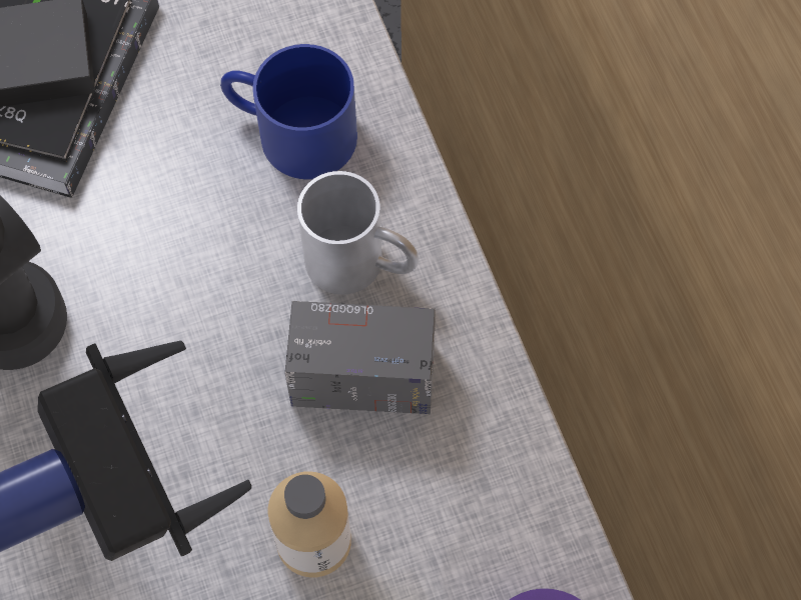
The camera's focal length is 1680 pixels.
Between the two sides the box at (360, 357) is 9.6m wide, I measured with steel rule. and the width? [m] About 0.1m, going by the photo. Is 9.6m a typo?
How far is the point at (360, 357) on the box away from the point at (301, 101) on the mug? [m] 0.3m.
